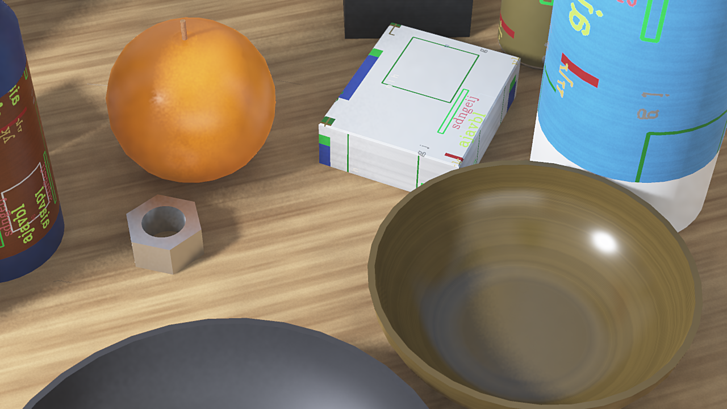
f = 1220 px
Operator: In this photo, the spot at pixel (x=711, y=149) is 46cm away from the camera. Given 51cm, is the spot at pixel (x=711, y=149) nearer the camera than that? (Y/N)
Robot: Y.
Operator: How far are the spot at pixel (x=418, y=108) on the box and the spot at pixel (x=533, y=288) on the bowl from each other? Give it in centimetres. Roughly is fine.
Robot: About 9cm.
